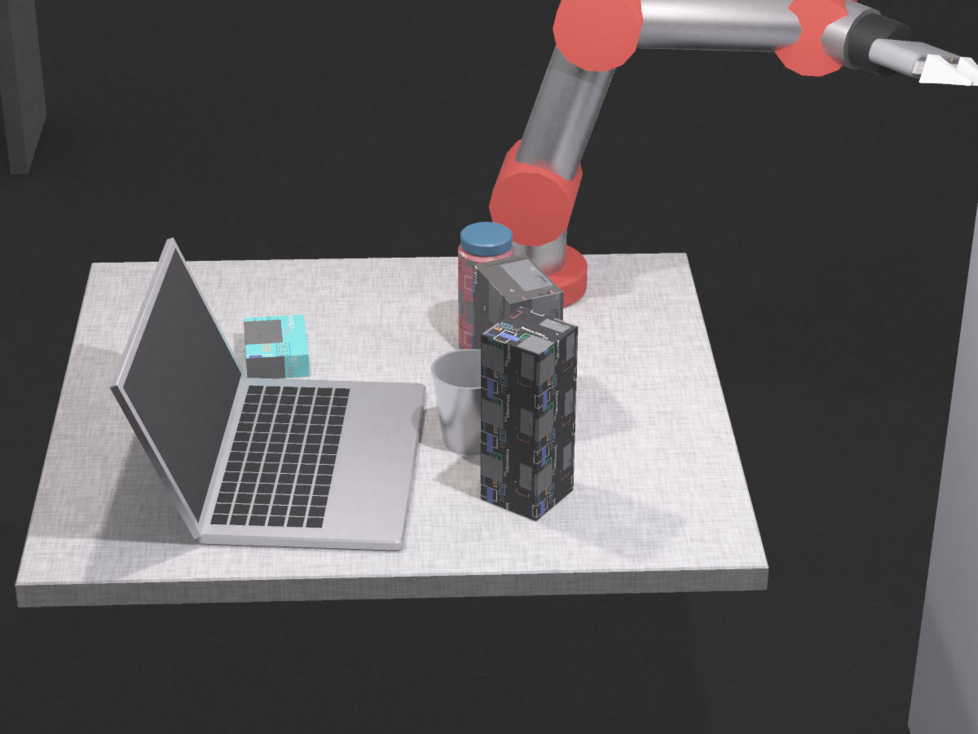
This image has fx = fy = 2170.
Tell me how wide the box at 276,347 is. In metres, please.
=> 0.07
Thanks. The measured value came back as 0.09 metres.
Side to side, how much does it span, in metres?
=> 0.09
